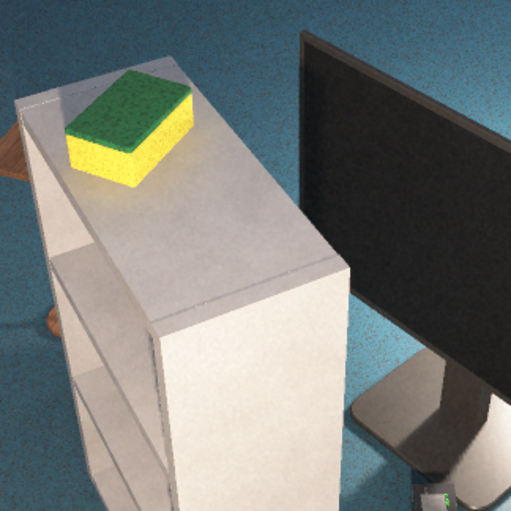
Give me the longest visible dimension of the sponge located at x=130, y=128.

10.4 centimetres

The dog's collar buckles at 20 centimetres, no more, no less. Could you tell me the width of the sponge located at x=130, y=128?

7.2 centimetres

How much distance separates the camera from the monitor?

119.1 centimetres

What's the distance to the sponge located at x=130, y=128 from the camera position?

89.4 centimetres

